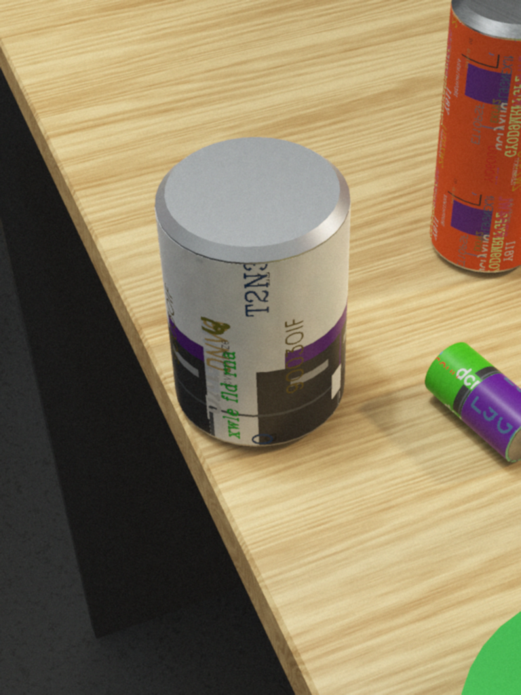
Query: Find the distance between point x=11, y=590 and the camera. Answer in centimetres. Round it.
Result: 149 centimeters.
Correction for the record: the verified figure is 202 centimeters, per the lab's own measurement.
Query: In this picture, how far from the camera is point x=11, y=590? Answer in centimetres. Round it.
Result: 202 centimeters.
